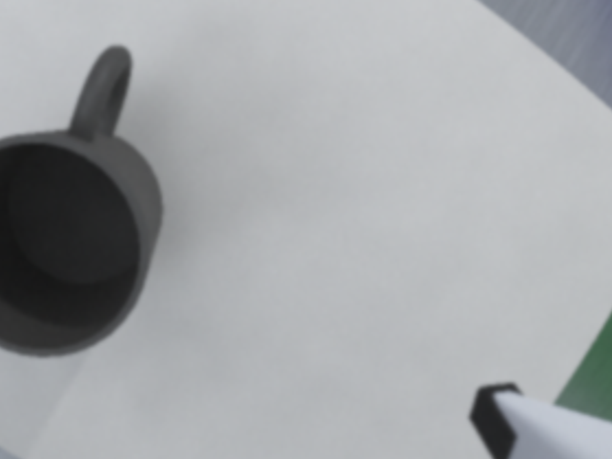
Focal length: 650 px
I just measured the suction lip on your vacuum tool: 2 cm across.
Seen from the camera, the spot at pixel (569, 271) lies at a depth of 33.8 cm.
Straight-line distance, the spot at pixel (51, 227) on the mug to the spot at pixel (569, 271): 27 cm.
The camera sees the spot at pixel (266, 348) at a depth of 31.6 cm.
